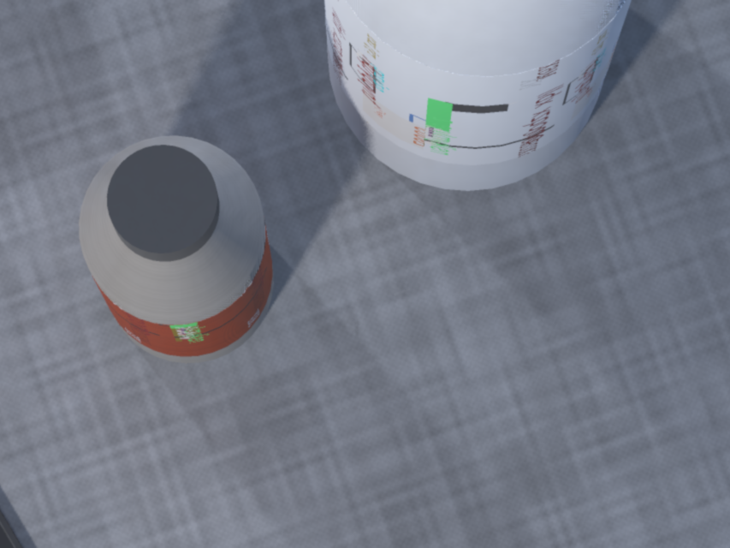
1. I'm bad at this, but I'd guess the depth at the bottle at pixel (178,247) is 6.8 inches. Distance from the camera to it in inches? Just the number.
32.3
